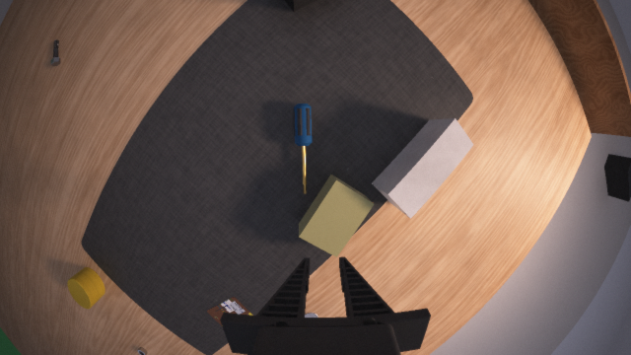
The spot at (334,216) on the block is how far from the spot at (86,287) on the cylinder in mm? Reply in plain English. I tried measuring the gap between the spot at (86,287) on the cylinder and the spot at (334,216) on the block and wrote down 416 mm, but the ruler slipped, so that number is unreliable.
A straight line from the spot at (86,287) on the cylinder to the spot at (334,216) on the block would be 374 millimetres long.
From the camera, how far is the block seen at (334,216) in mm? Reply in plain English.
The camera sees the block seen at (334,216) at a depth of 233 millimetres.
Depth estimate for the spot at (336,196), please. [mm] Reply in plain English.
The distance from the camera to the spot at (336,196) is 229 millimetres.
